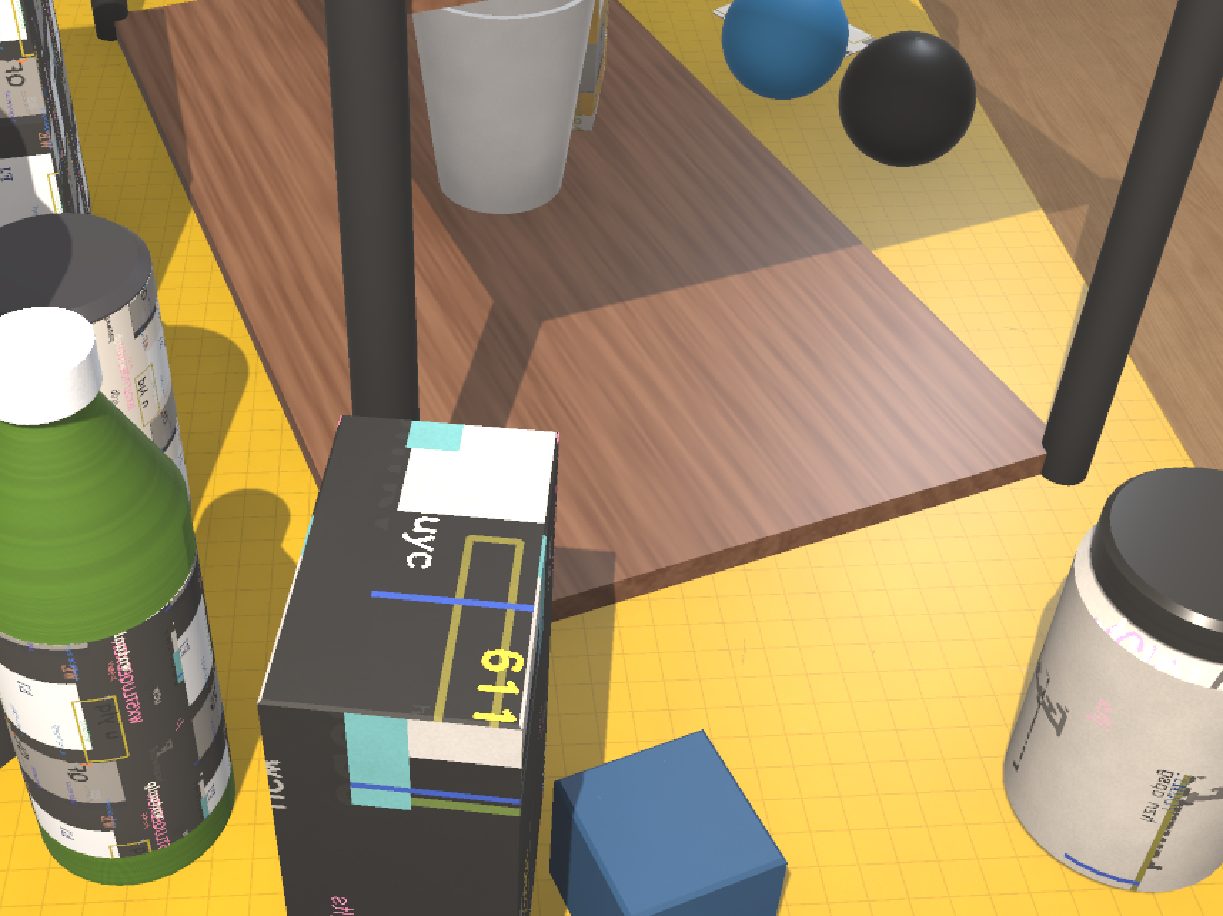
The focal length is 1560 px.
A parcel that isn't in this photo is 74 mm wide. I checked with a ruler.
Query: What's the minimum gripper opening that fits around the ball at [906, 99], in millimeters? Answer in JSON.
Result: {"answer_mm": 65}
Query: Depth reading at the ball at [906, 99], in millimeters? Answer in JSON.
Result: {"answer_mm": 747}
